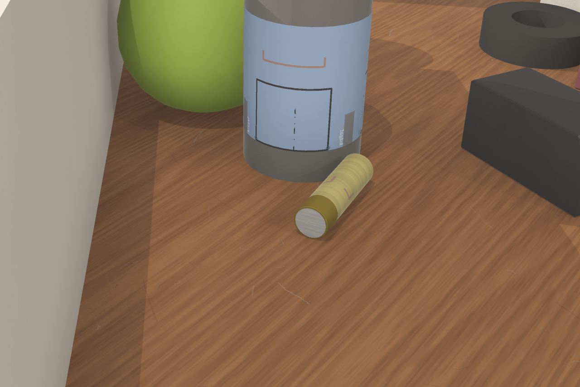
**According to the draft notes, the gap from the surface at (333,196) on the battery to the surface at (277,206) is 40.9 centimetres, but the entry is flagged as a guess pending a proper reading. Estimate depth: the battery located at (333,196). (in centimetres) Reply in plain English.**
The distance between the lens and the battery located at (333,196) is 33 centimetres.

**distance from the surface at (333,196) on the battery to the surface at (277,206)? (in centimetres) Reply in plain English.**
The 3D distance between the surface at (333,196) on the battery and the surface at (277,206) comes to 2.8 centimetres.

